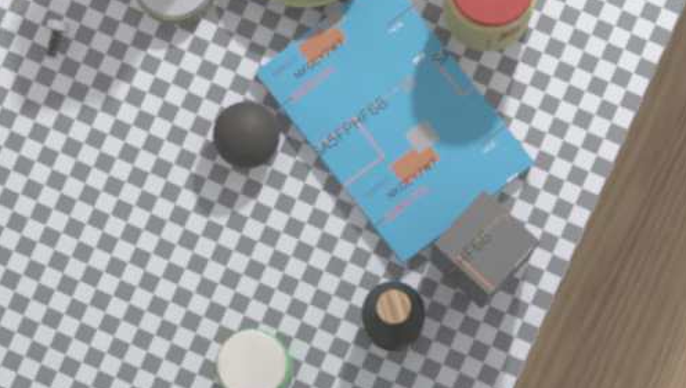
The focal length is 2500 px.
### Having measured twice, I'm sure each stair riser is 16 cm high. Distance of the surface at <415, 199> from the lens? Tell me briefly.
About 247 cm.

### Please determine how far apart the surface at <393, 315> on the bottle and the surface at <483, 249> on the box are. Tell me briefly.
It comes to 11 cm.

